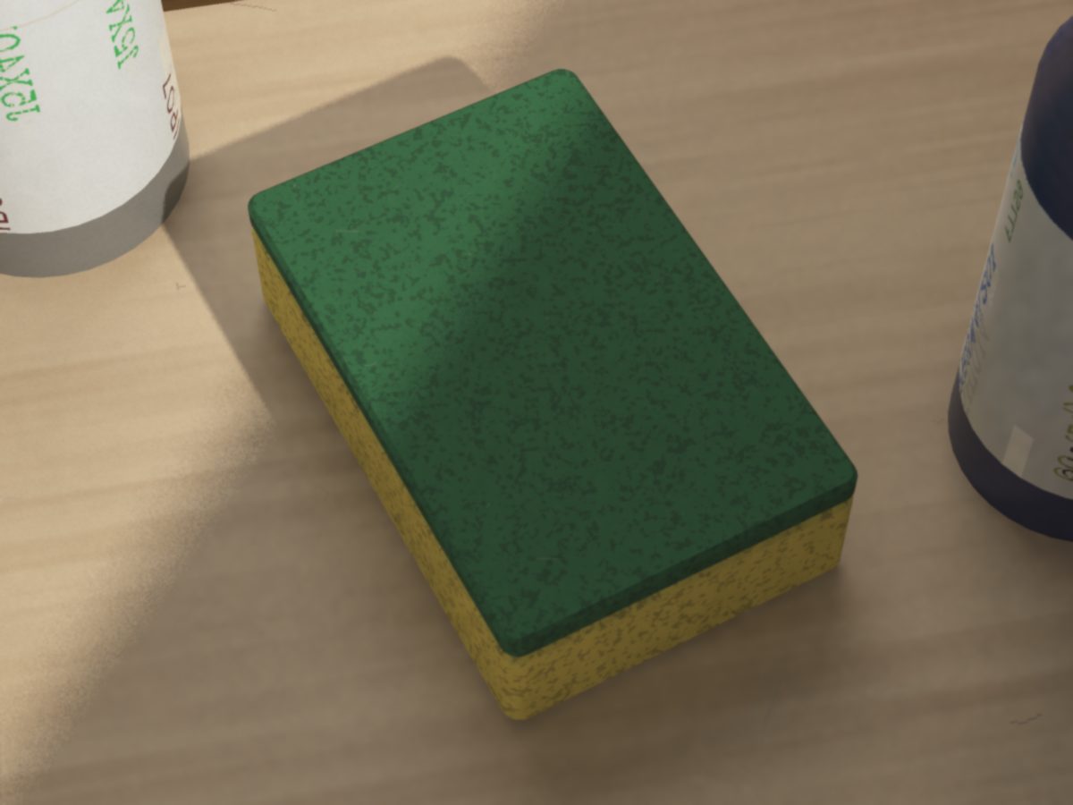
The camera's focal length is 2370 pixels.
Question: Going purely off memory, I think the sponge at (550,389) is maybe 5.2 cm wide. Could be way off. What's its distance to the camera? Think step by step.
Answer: Physical span ~ 7.5 cm
Edges: (370, 481), (721, 278)
Span in the image = sqrt((721 - 370)**2 + (481 - 278)**2) = 405 px
Depth = focal length * physical span / span in the image = 2370 * 7.5 / 405 = 43.9 cm
